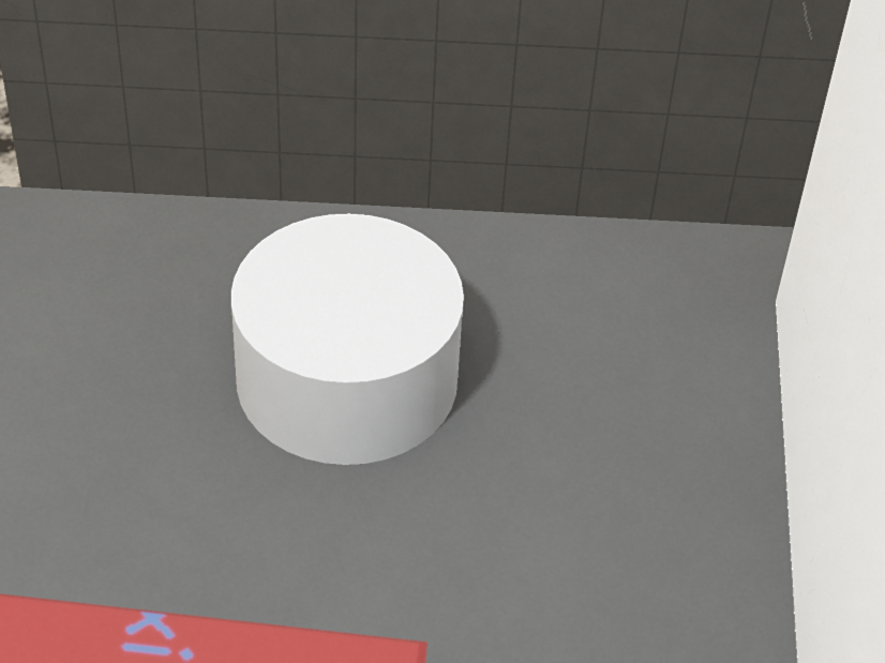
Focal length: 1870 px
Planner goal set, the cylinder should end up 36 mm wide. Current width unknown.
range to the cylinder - 302 mm.
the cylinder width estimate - 37 mm.
